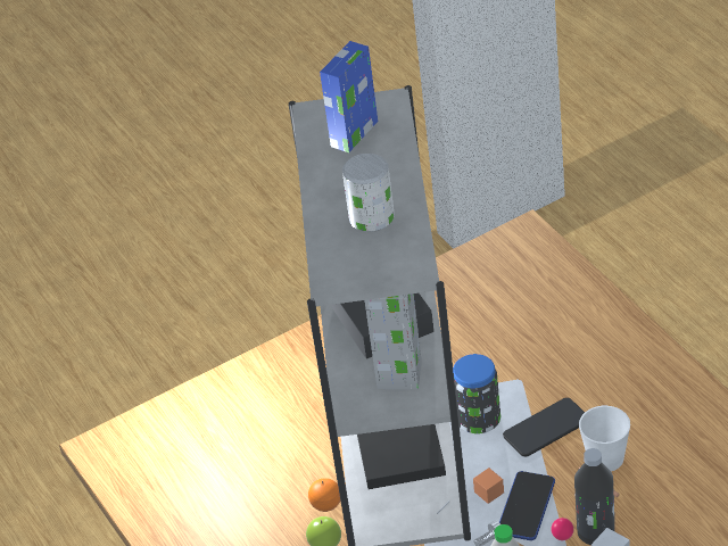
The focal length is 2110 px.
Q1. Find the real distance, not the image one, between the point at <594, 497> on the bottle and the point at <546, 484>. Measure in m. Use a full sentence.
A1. From the point at <594, 497> on the bottle to the point at <546, 484> it is 0.2 m.

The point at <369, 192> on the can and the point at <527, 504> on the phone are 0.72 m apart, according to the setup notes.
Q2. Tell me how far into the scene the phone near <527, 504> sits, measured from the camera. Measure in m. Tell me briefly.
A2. The phone near <527, 504> is at a depth of 3.69 m.

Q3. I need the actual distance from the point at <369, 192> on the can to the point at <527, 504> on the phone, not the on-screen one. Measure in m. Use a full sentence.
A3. Measured in 3D, the distance from the point at <369, 192> on the can to the point at <527, 504> on the phone is 0.72 m.

